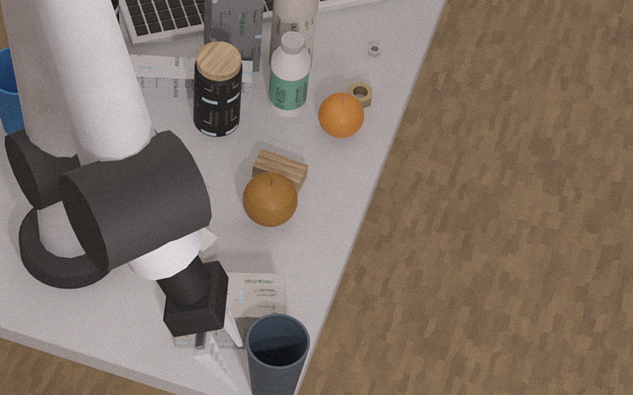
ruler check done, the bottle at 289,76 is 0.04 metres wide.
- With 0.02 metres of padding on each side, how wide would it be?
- 0.08 metres
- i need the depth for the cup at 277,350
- ~1.59 metres
